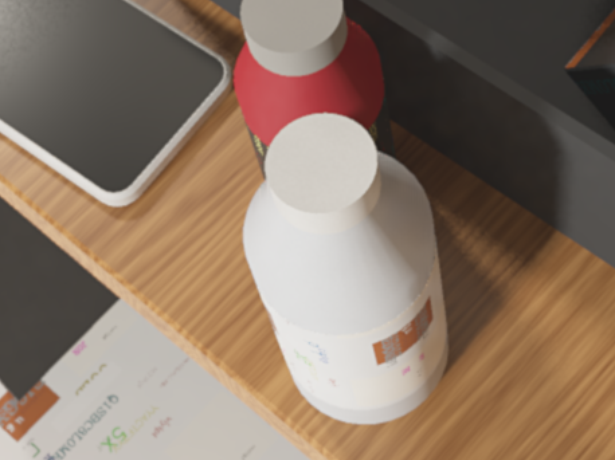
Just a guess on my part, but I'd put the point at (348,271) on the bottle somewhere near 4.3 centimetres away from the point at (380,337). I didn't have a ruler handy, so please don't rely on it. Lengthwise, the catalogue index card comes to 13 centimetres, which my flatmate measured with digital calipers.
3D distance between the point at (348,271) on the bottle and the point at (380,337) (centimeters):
3.6
